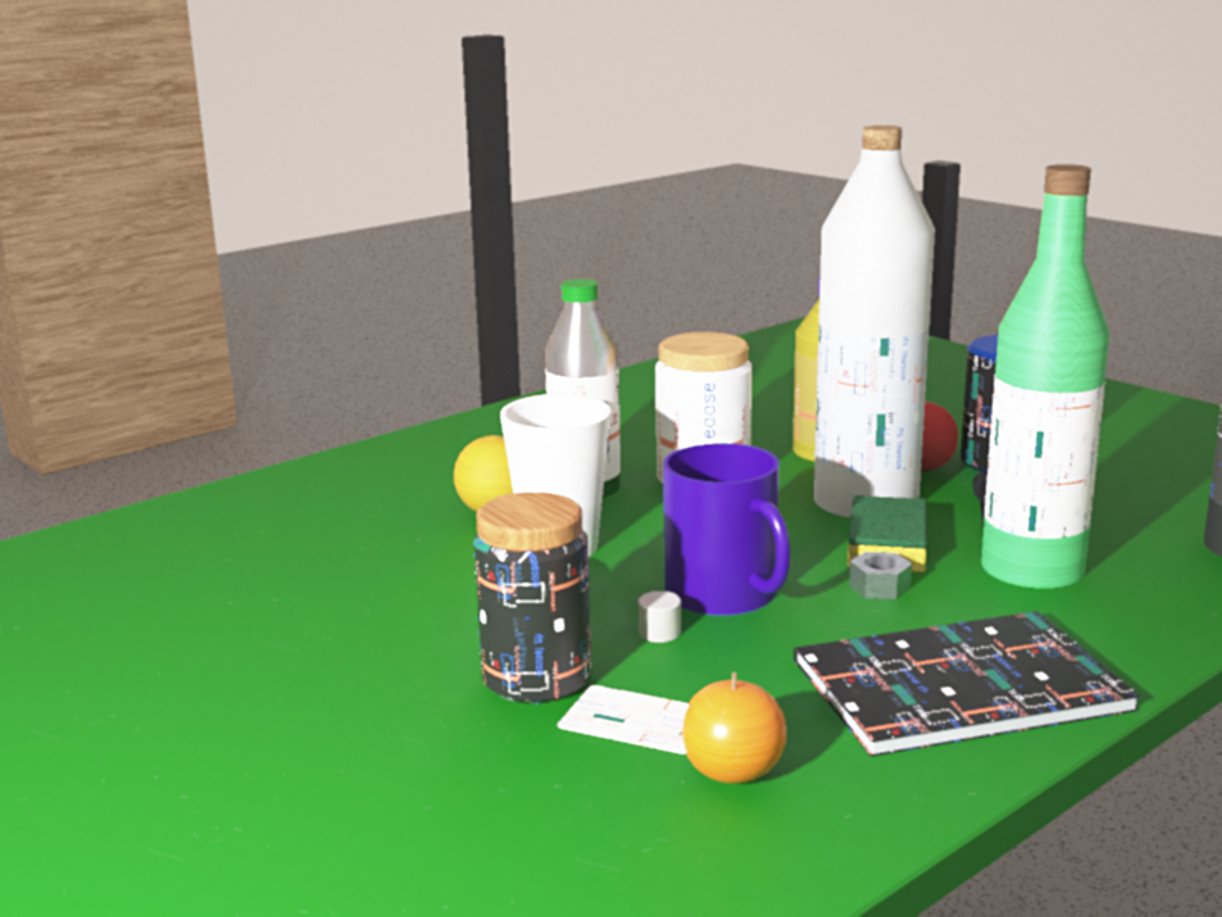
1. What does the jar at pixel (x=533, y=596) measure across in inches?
2.8 inches
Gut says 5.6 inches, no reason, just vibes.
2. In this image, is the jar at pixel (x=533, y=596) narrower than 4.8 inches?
Yes
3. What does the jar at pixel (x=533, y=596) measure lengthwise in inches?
5.3 inches
